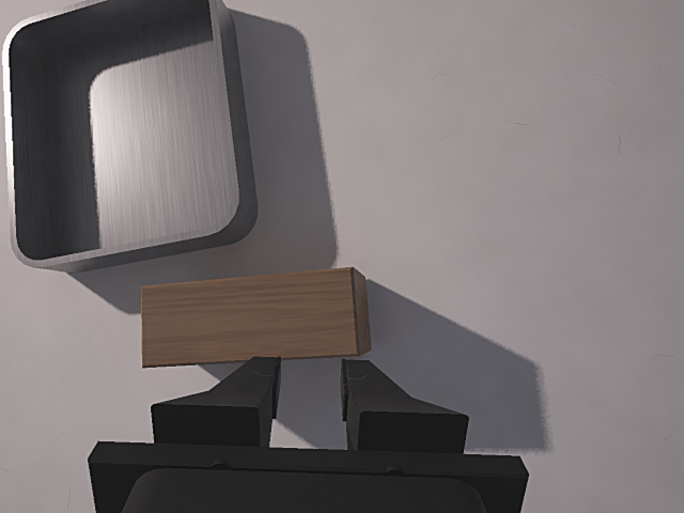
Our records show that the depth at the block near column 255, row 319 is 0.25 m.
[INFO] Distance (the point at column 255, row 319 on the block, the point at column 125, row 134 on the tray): 0.183 m
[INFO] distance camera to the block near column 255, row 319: 0.25 m
